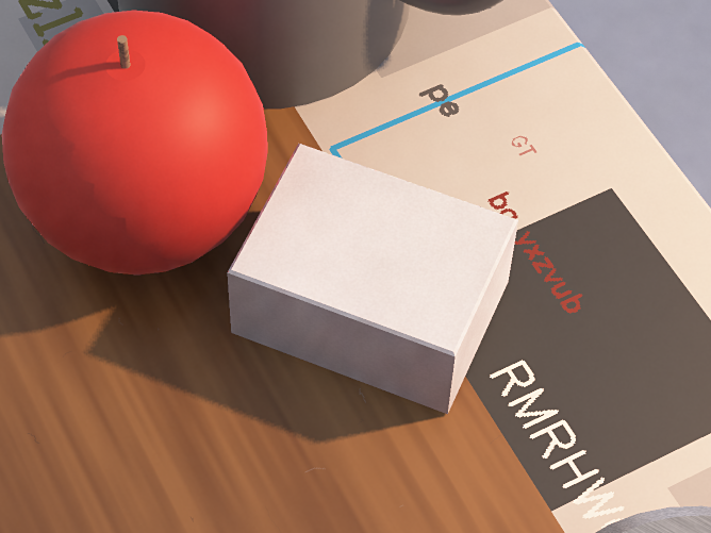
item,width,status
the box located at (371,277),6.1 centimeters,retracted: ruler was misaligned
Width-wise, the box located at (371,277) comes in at 6.8 centimeters.
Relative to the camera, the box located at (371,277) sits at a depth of 49 centimeters.
